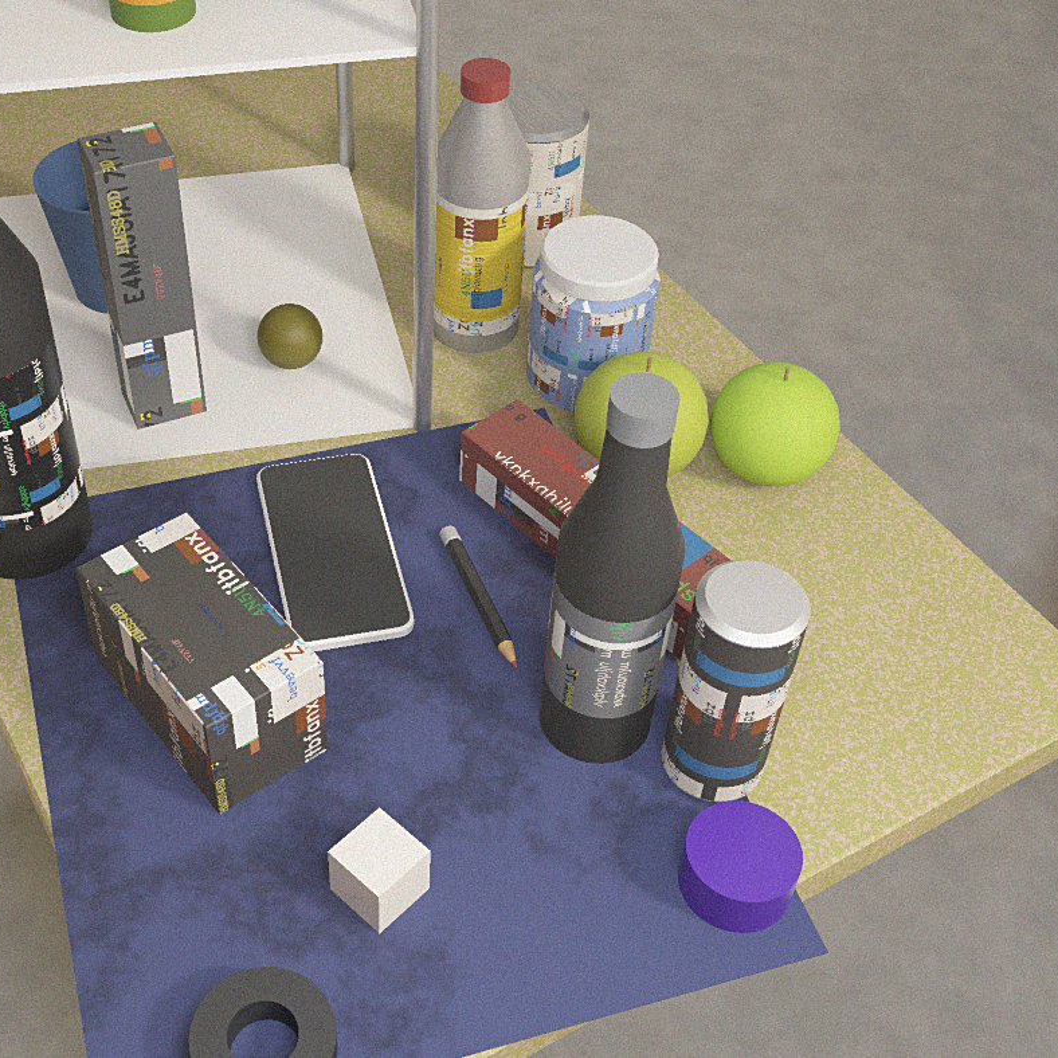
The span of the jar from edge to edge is 7.6 cm.
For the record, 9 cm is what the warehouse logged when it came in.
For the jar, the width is 9 cm.
